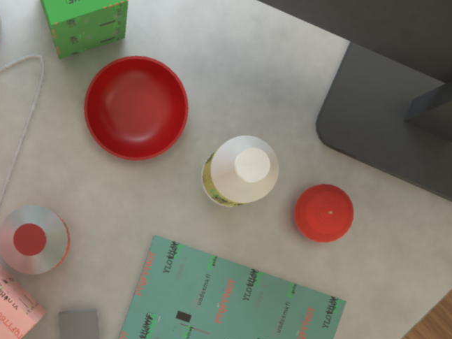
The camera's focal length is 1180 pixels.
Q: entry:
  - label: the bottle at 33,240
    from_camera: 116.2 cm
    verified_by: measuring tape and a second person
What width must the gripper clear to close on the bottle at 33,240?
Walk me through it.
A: Depth = 116.2 cm, as given
Endpoints: (1, 224), (65, 256)
Span in pixels = √((65 - 1)² + (256 - 224)²) = 72 px
Physical span = depth · span in pixels / focal length = 116.2 · 72 / 1180 = 7.1 cm
